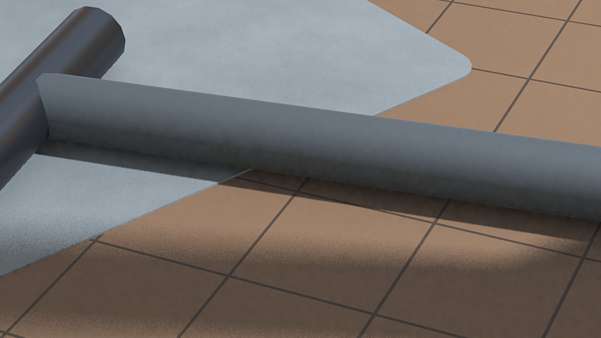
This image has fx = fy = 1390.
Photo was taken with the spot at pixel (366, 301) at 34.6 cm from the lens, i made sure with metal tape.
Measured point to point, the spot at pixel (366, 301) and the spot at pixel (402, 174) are 4.2 cm apart.
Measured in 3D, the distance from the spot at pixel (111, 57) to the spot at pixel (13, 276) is 9.9 cm.
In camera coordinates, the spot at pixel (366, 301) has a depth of 34.6 cm.
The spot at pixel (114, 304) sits 35 cm from the camera.
